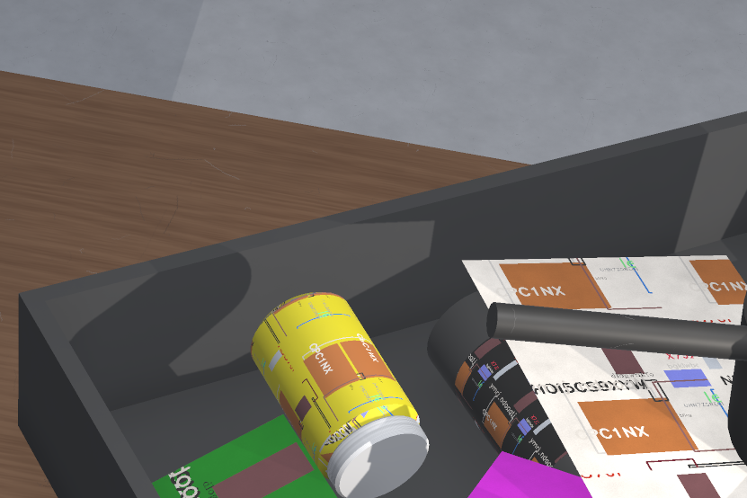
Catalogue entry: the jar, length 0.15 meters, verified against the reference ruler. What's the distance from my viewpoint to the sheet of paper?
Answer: 1.69 meters
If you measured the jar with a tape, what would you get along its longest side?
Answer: 0.15 meters
